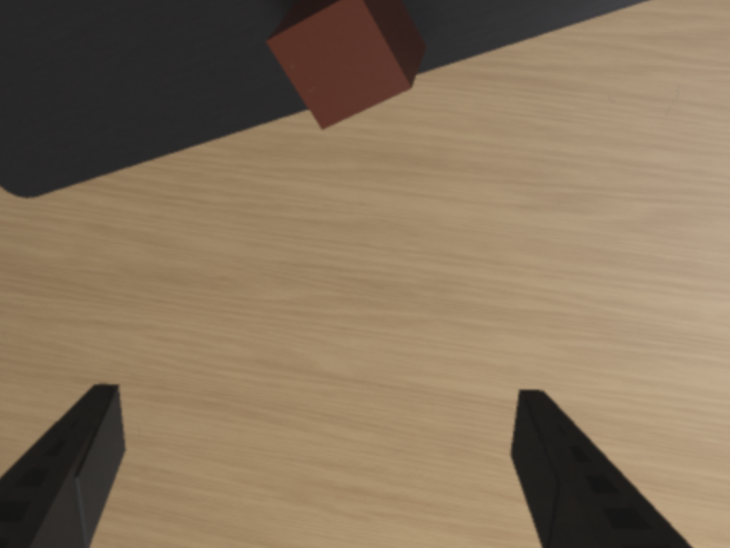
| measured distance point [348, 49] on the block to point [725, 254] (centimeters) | 15.5 |
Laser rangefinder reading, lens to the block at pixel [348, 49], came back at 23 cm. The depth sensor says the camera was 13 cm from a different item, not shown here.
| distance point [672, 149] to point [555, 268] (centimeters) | 6 |
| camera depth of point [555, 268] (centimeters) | 30.2 |
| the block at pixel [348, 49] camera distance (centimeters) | 23 |
